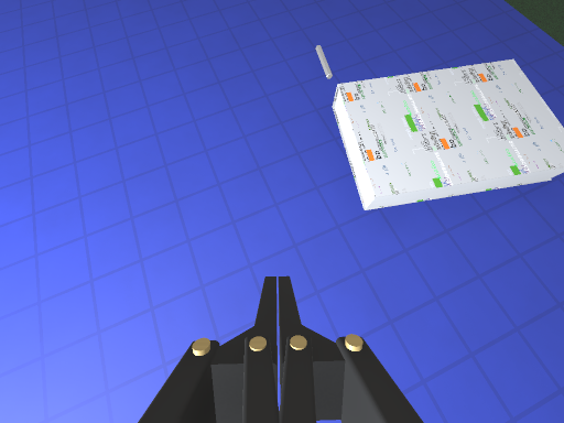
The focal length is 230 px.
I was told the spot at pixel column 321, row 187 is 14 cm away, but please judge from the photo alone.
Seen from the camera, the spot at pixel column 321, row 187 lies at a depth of 25.3 cm.
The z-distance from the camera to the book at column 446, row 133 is 23.4 cm.
